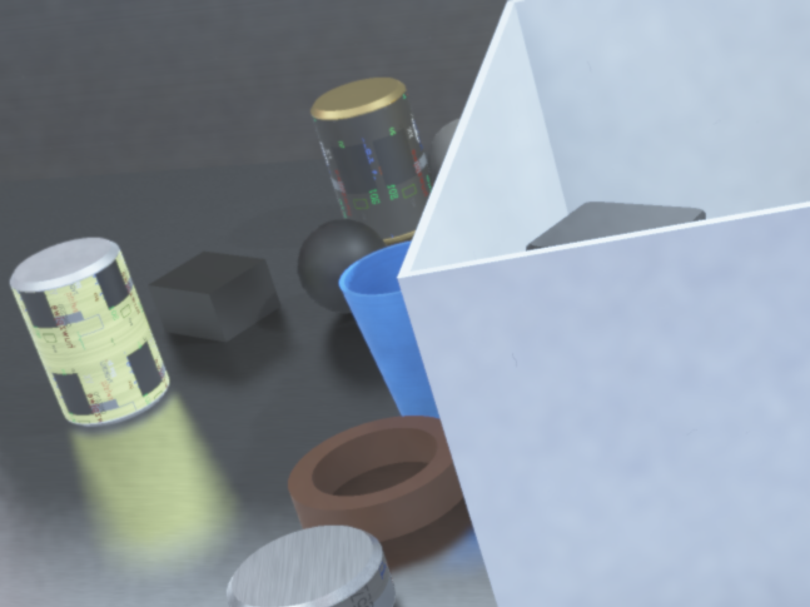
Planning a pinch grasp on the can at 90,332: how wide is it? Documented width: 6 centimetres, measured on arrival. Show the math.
Real size = 6.0 cm (your figure)
There's nothing to calculate: the width is 6.0 cm.
